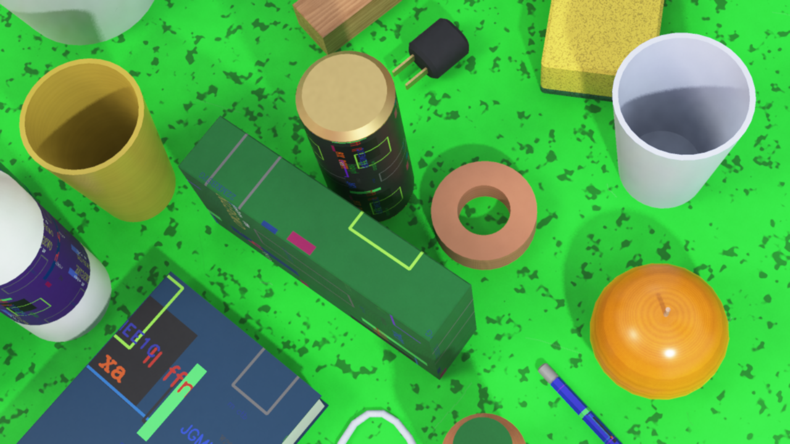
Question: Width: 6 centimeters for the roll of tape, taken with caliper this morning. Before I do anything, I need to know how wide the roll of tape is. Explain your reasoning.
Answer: Real size = 6.0 cm (as stated)
Answer: 6.0 cm
